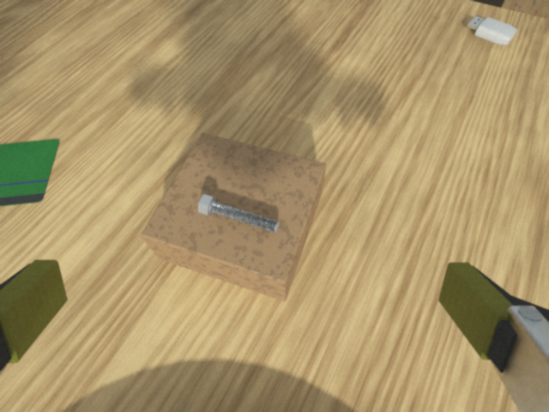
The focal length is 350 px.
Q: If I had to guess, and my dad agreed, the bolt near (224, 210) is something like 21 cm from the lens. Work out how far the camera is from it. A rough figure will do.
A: About 17 cm
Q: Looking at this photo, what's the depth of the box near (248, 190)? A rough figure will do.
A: About 18 cm
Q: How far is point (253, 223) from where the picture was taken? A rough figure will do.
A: About 17 cm
